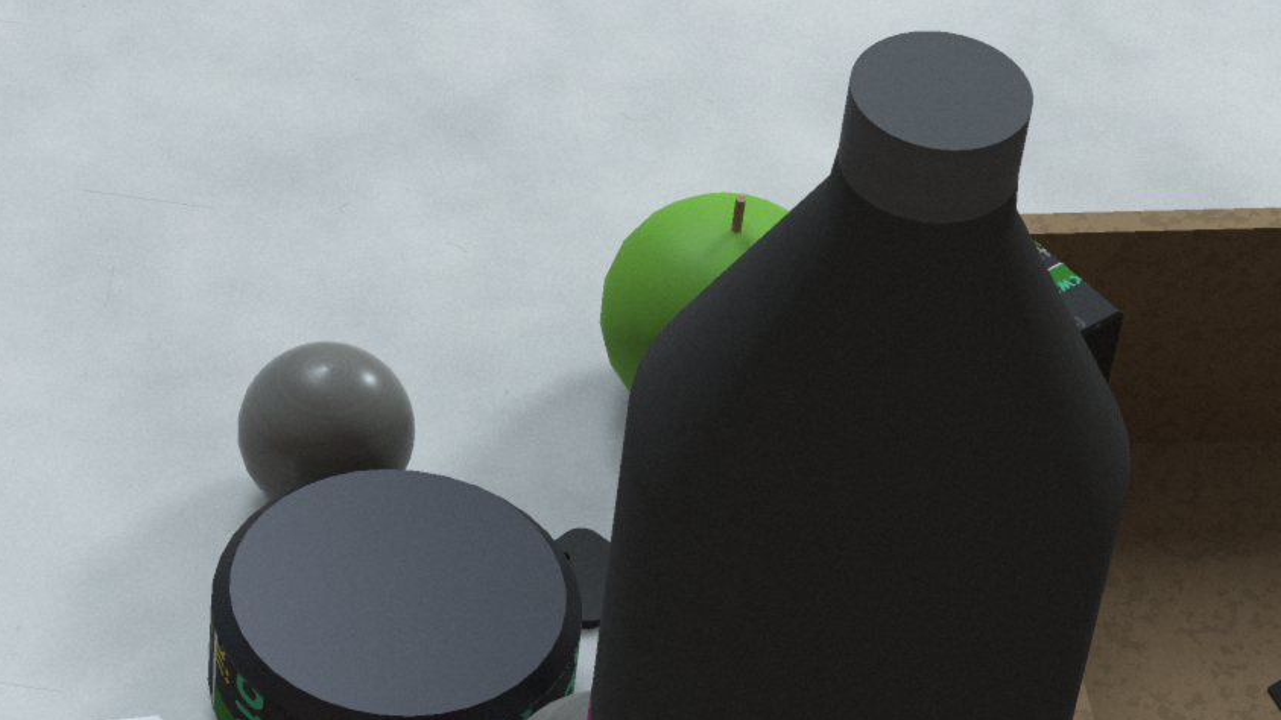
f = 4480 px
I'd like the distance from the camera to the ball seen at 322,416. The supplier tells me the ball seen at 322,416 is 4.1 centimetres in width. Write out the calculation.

Actual size = 4.1 cm (as stated)
Opposite edges: (237, 433), (406, 394)
Size in the image = sqrt((406 - 237)**2 + (433 - 394)**2) = 173 px
Distance = focal length * actual size / size in the image = 4480 * 4.1 / 173 = 106.2 cm
